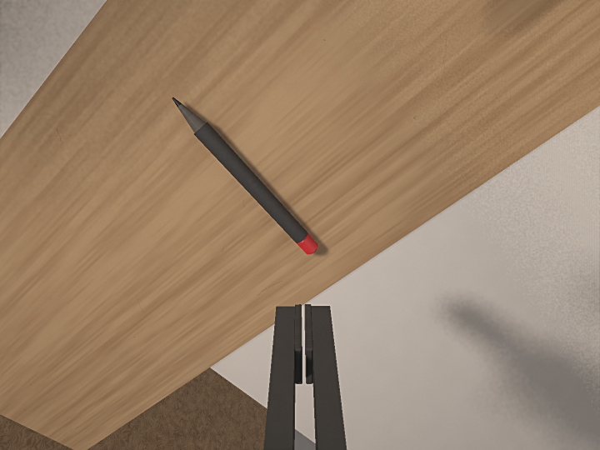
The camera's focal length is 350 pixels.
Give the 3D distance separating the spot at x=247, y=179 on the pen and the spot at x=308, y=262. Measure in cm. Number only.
8
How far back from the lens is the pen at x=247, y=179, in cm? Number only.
21.2
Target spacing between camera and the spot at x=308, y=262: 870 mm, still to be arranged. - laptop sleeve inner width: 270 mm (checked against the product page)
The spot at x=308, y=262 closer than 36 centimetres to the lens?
Yes.
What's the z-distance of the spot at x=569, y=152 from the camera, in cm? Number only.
21.9
